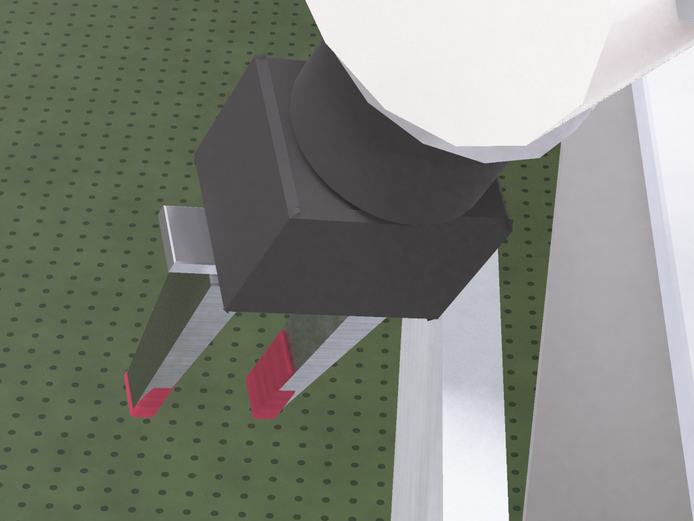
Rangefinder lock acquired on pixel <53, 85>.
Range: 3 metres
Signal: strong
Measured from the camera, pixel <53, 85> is 3 metres away.
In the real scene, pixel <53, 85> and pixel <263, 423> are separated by 0.77 metres, point to point.
